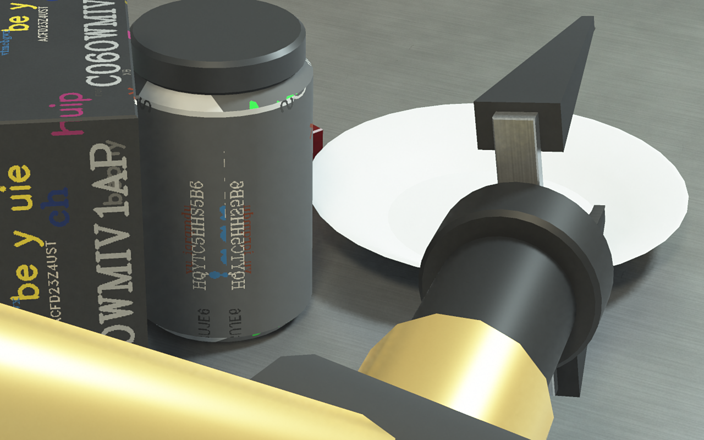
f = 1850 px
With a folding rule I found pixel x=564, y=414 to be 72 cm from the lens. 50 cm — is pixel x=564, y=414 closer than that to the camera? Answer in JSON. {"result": false}
